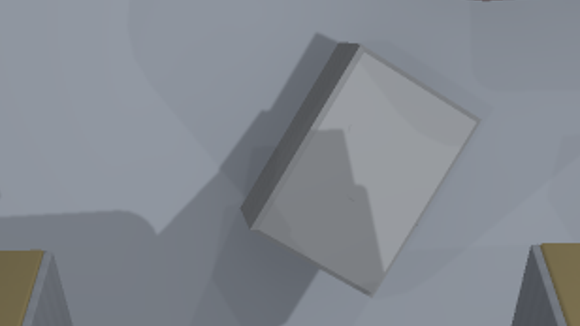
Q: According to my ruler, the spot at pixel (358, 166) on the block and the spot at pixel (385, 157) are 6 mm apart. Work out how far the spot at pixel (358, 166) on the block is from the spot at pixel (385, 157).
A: 6 mm.
